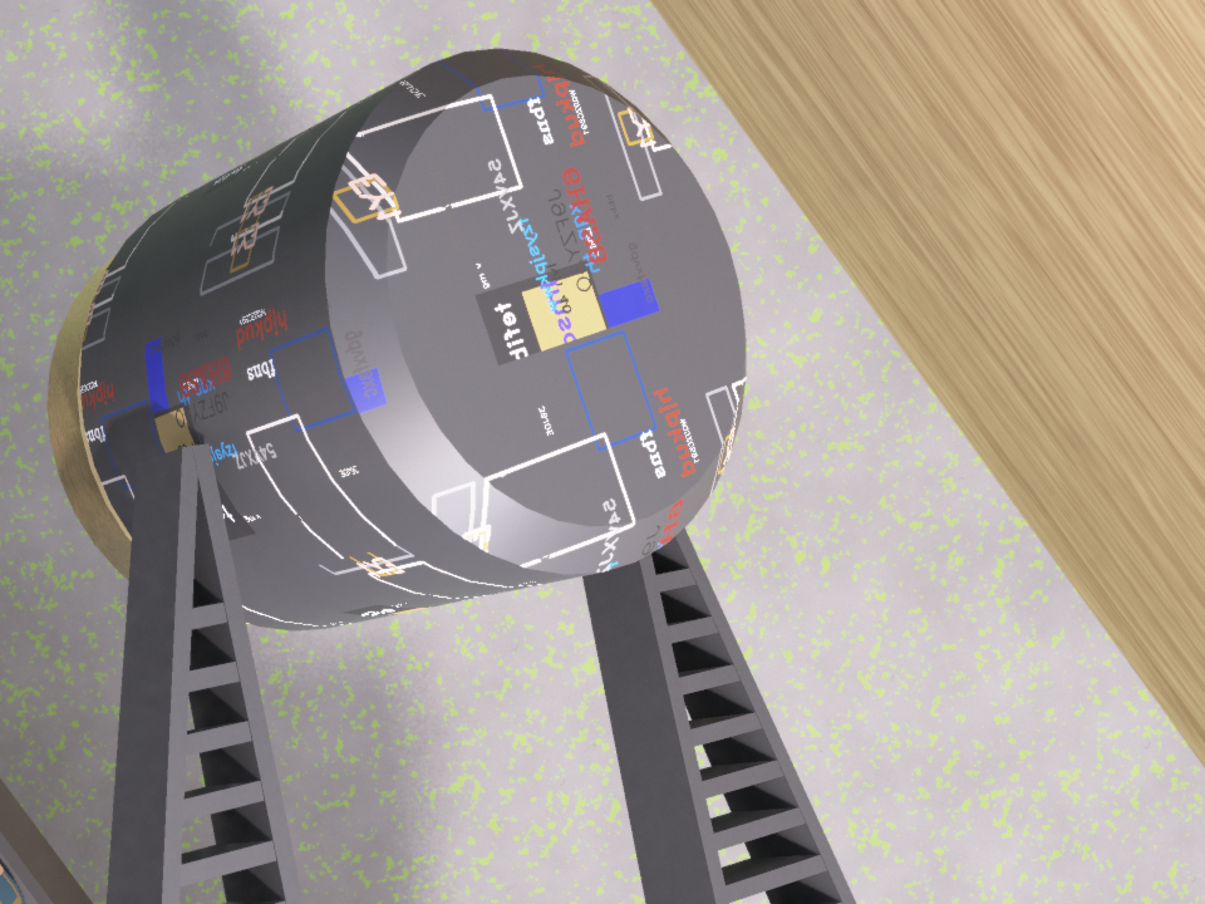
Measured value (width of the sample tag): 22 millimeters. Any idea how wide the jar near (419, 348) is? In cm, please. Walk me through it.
Distance from the camera ≈ 33.0 cm
Edges: (278, 144), (516, 589)
Size in the image = √((516 − 278)² + (589 − 144)²) = 505 px
Focal length ≈ 2240 px
Real size = distance from the camera × size in the image ÷ focal length = 33.0 × 505 ÷ 2240 = 7.4 cm
